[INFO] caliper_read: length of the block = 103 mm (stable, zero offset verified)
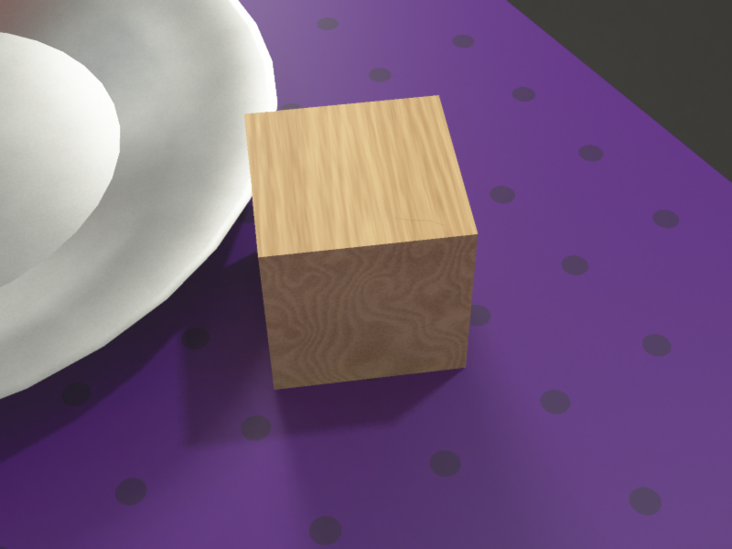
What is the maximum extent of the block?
103 mm

